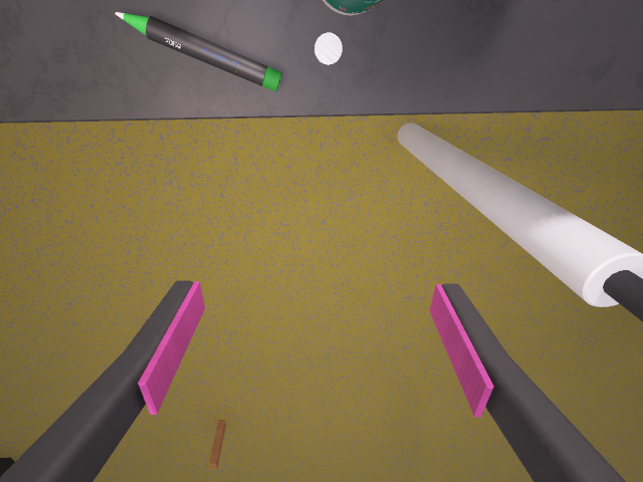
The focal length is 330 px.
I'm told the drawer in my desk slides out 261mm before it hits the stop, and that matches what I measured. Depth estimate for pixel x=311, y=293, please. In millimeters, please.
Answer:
1629mm
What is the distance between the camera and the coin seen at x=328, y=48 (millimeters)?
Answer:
304mm
